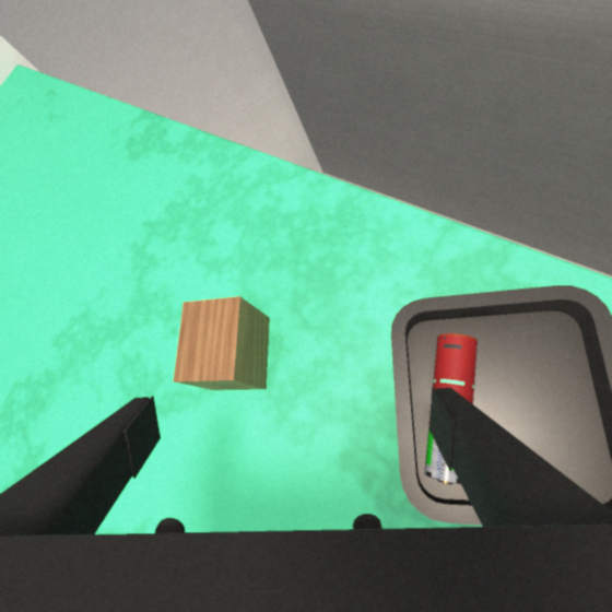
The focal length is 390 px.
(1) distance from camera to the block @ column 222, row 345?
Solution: Roughly 20 cm from the viewpoint.
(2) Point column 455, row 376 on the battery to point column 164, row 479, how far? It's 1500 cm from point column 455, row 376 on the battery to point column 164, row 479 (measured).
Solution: Roughly 17 cm. The 1500 cm figure must have the wrong number or unit.
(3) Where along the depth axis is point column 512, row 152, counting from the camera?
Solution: Somewhere near 64 cm.
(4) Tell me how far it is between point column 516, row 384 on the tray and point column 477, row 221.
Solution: The distance is about 79 cm.
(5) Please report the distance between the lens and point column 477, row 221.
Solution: Looks like 88 cm.
